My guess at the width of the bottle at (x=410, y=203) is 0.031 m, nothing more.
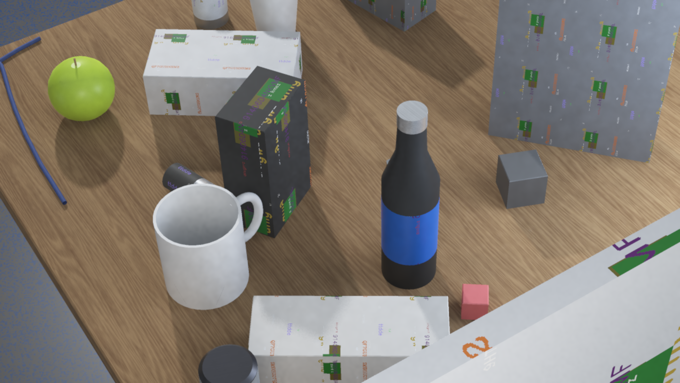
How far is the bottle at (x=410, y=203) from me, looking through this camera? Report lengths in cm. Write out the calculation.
Physical size ≈ 5.8 cm
Endpoints: (381, 195), (439, 195)
Size in pixels = 439 − 381 = 58 px
Focal length ≈ 1200 px
Distance = focal length × physical size / size in pixels = 1200 × 5.8 / 58 = 120.0 cm
